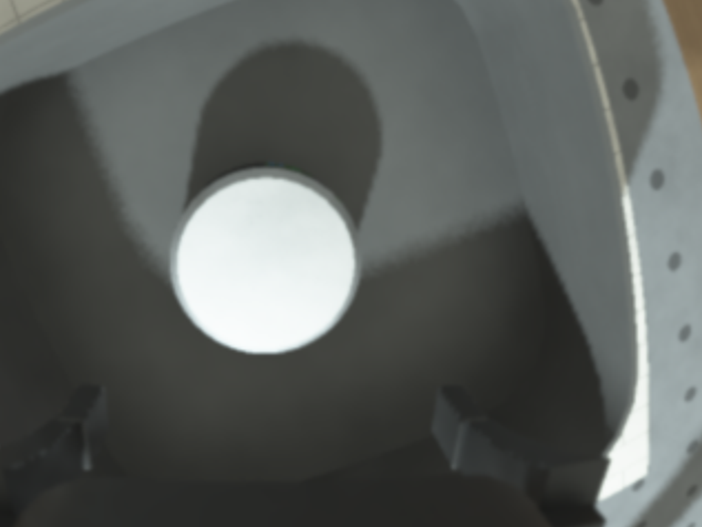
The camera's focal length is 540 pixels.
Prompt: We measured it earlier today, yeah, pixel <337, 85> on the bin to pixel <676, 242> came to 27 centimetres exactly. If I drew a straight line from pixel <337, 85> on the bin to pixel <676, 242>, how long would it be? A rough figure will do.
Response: 27 centimetres.

